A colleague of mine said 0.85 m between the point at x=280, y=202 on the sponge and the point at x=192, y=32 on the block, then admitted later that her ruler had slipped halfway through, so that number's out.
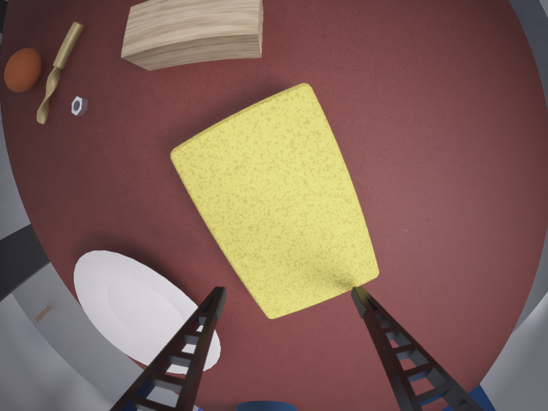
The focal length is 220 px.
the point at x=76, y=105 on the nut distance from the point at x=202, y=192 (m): 0.13
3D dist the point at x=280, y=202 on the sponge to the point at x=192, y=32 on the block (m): 0.09
